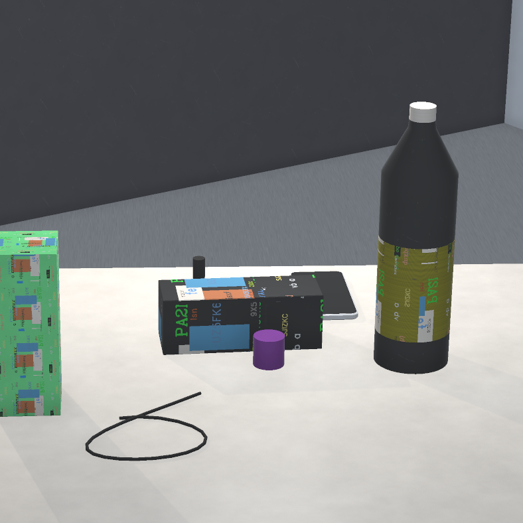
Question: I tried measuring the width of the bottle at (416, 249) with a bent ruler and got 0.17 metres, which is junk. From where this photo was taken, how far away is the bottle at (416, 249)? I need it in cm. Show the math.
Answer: Actual size: about 8.7 cm
Endpoints: (378, 236), (454, 239)
Apparent size = sqrt((454 - 378)^2 + (239 - 236)^2) = 76 px
Focal length: about 1840 px
Depth = focal length * actual size / apparent size = 1840 * 8.7 / 76 = 210.6 cm
